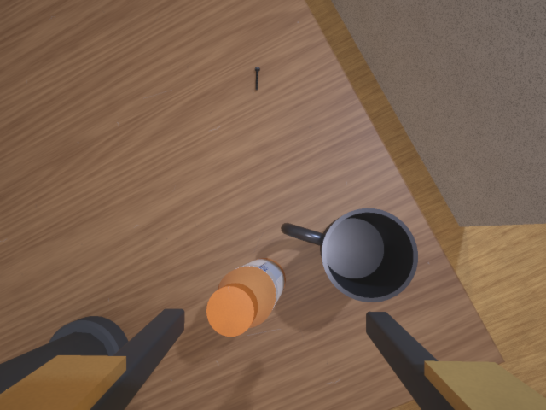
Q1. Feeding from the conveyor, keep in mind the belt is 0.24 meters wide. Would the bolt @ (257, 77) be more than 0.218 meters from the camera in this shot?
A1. yep

